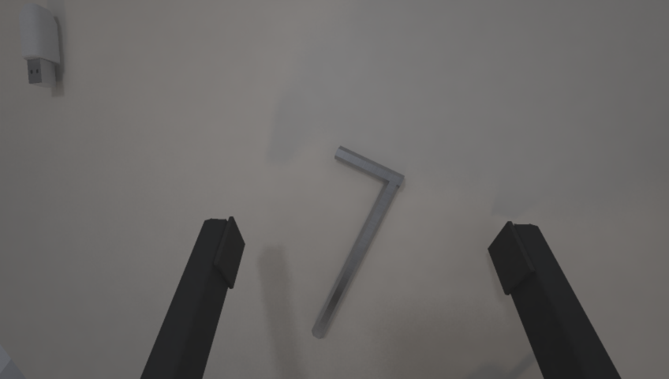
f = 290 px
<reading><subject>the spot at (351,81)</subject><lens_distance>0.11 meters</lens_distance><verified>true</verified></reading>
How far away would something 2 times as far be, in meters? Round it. 0.22
